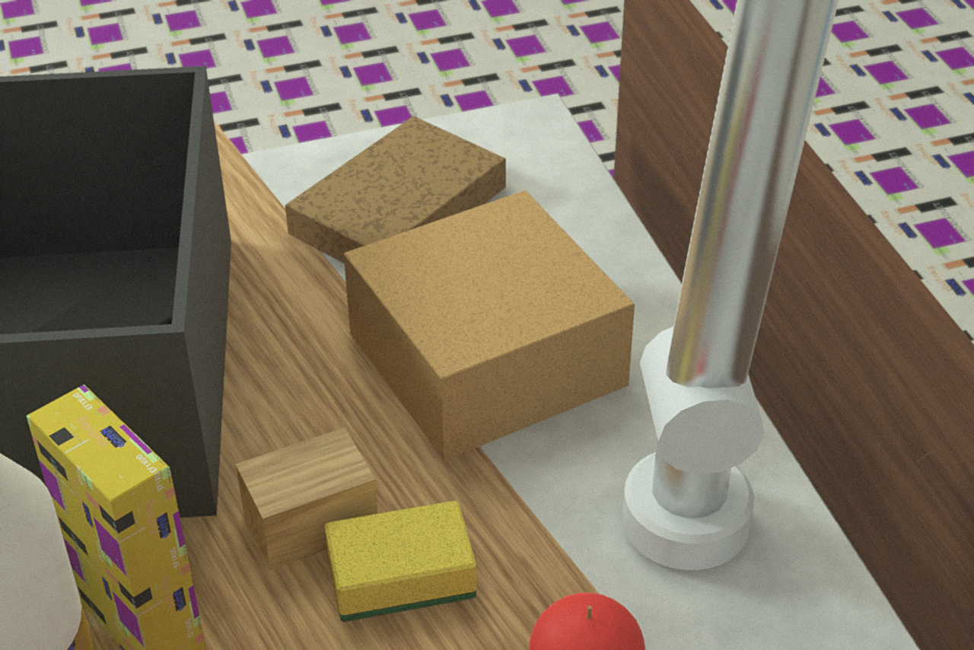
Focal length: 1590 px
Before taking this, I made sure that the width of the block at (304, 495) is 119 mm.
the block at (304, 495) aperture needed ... 119 mm.
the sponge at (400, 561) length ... 117 mm.
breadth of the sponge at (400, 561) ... 84 mm.
